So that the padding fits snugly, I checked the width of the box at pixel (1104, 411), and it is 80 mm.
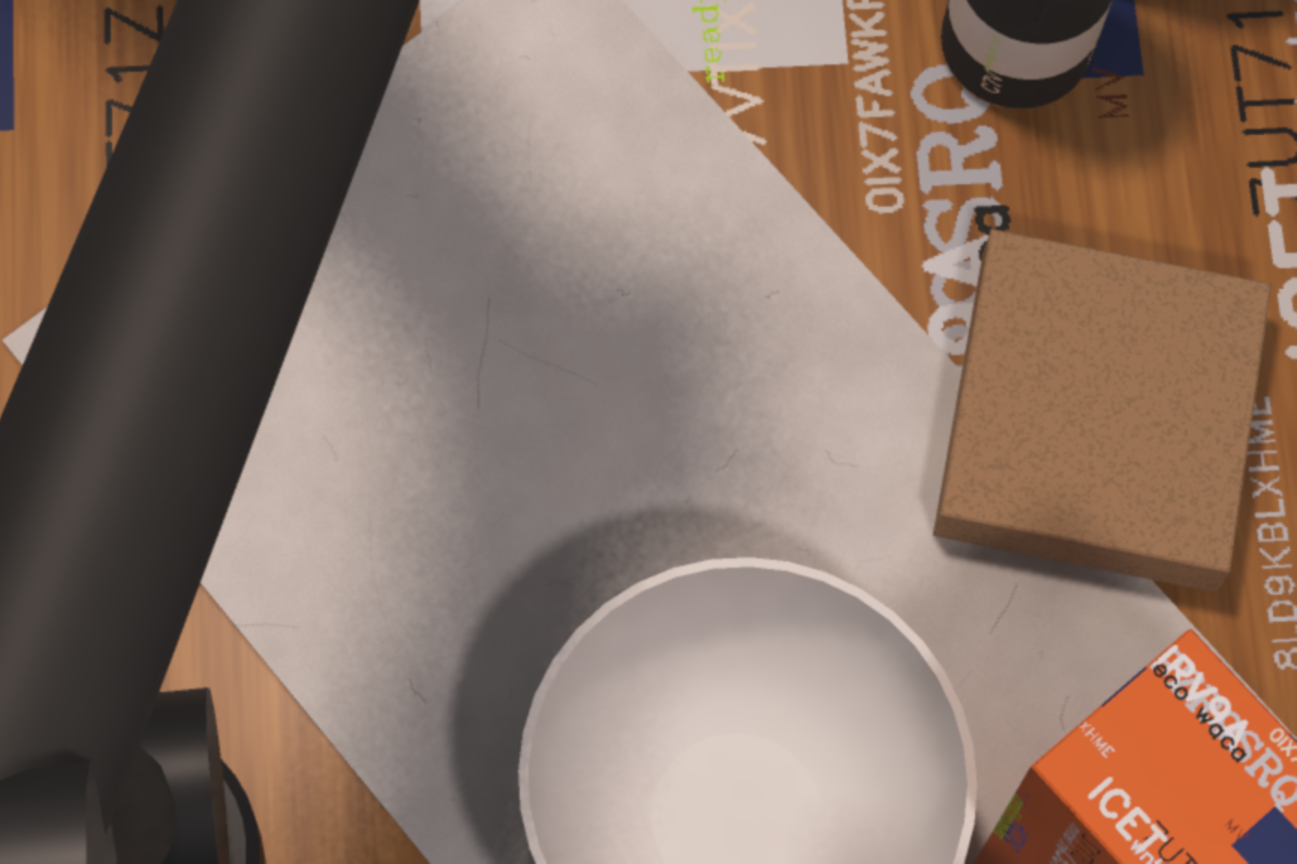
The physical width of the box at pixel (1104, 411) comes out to 80 mm.
